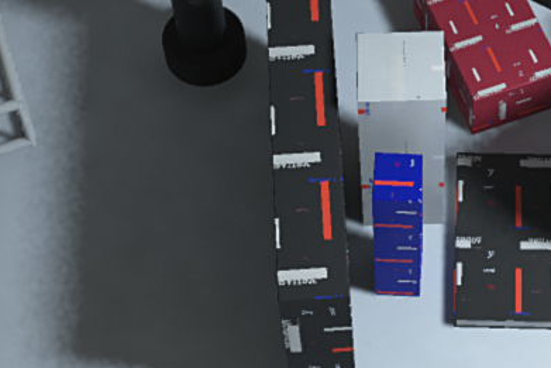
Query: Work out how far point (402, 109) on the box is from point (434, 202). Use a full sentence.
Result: The direct distance between point (402, 109) on the box and point (434, 202) works out to 0.16m.
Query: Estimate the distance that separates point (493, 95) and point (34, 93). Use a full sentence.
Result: From point (493, 95) to point (34, 93) it is 0.45m.
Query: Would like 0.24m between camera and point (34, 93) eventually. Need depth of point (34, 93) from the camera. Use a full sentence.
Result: The camera is separated from point (34, 93) by 1.7m.
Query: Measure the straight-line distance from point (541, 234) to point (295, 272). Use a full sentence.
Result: Going straight from point (541, 234) to point (295, 272) covers 0.3m.
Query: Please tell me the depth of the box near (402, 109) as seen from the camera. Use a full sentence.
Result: The box near (402, 109) sits 1.43m from the camera.
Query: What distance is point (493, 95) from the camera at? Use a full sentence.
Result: Point (493, 95) is at a depth of 1.6m.
